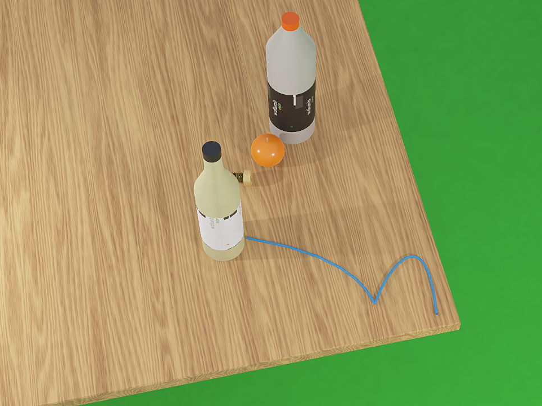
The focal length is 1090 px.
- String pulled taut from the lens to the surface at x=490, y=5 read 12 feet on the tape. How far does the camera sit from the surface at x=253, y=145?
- Depth: 8 feet.
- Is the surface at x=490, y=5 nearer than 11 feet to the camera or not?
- nope
